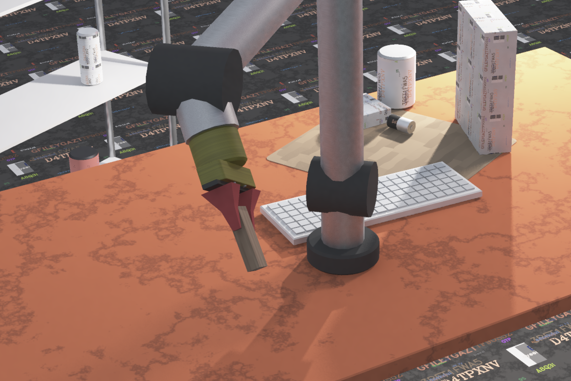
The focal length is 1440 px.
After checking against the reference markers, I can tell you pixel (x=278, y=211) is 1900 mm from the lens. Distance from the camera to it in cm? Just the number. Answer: 190
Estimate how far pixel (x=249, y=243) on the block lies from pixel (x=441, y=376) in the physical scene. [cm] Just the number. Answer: 147
